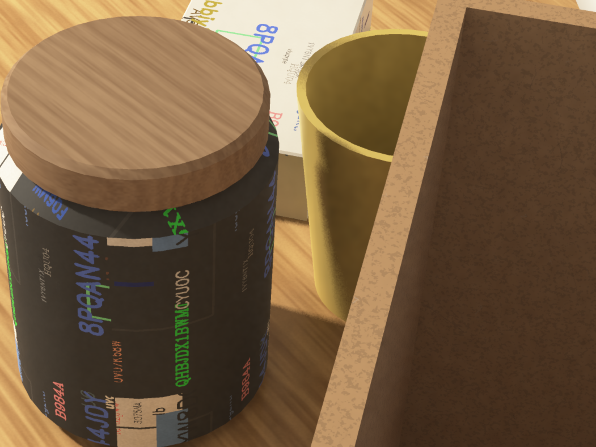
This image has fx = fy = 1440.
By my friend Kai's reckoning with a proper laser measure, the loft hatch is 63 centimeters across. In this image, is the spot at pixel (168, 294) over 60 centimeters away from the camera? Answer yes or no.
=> No.
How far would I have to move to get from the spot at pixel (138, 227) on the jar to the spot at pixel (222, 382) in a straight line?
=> About 7 centimeters.
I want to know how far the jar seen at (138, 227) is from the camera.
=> About 39 centimeters.
